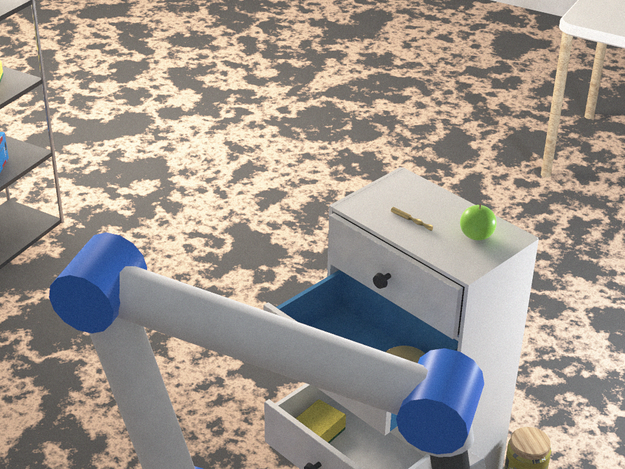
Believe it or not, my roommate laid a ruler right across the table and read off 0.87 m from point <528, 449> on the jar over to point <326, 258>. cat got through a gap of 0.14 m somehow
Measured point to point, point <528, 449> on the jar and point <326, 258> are 0.87 m apart.
